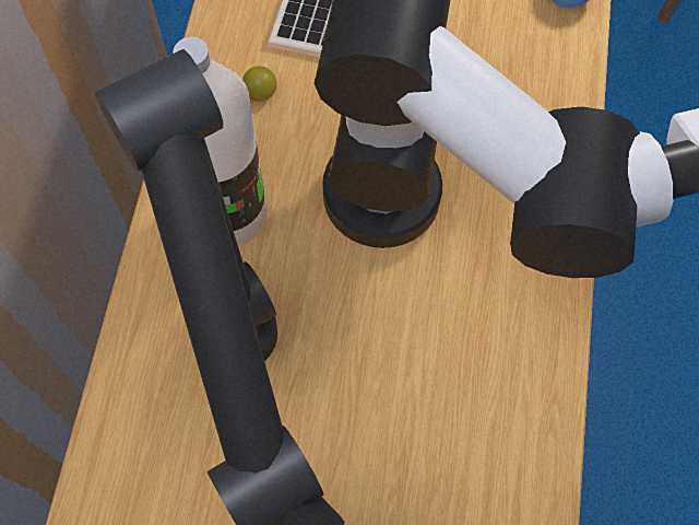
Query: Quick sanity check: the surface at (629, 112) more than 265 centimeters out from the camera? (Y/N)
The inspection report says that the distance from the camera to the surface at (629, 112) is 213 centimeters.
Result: N
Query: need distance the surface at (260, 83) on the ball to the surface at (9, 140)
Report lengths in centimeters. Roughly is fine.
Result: 37 centimeters
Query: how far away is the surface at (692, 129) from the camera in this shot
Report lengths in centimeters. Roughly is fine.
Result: 84 centimeters
